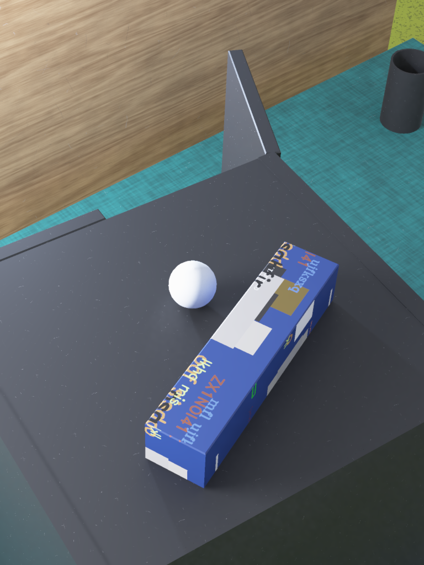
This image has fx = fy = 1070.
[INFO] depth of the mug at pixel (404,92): 1653 mm
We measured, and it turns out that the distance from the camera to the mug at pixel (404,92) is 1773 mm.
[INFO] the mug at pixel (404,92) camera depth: 1773 mm
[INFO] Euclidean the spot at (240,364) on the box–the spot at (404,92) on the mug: 1111 mm
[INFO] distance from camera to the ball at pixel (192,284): 834 mm
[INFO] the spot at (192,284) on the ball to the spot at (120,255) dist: 93 mm
